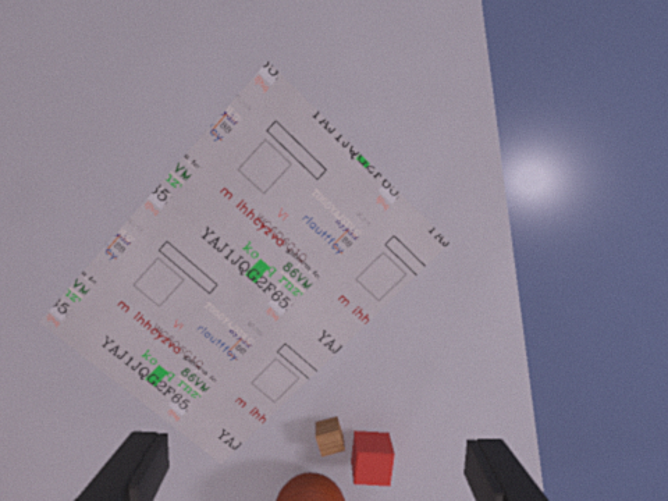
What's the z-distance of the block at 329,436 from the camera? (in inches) 16
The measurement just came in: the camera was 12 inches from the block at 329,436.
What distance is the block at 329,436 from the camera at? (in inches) 12
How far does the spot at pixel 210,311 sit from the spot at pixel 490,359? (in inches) 7.5
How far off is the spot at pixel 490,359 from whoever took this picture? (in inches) 12.4
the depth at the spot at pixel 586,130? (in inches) 32.7
